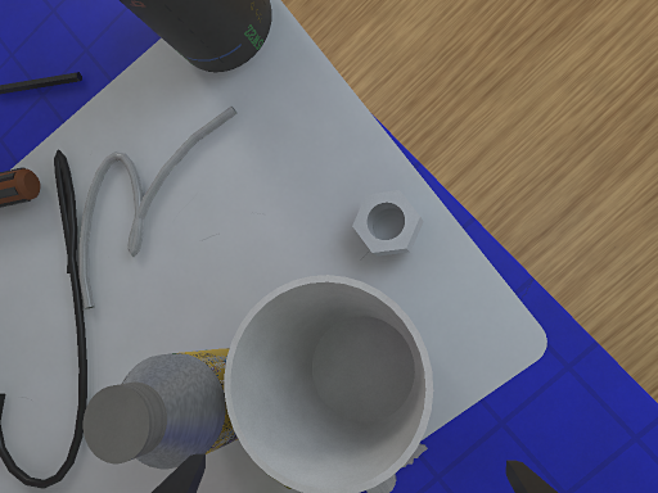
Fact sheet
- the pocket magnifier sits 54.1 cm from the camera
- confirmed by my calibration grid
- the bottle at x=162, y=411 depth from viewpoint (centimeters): 23.3
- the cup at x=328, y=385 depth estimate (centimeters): 31.9
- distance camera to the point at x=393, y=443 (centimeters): 25.5
